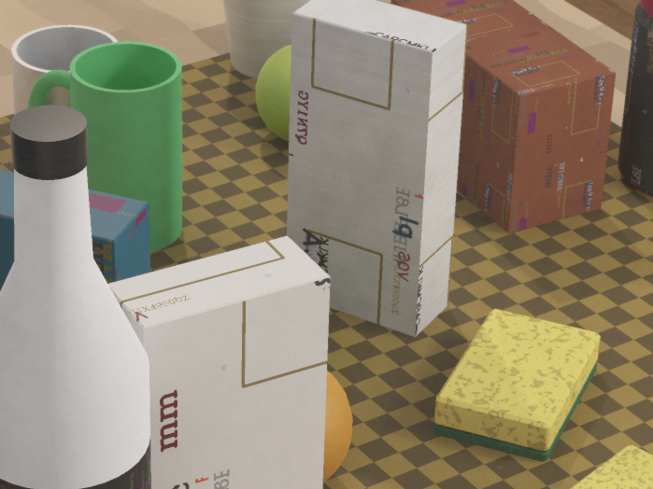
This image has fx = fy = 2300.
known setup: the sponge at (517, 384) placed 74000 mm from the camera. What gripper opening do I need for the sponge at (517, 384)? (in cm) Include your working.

74000 mm can't be right, so I'll go by the picture.
Distance from the camera ≈ 123.9 cm
Endpoints: (455, 368), (579, 399)
Apparent span = √((579 - 455)² + (399 - 368)²) = 128 px
Actual span = distance from the camera × apparent span / focal length = 123.9 × 128 / 2300 = 6.9 cm
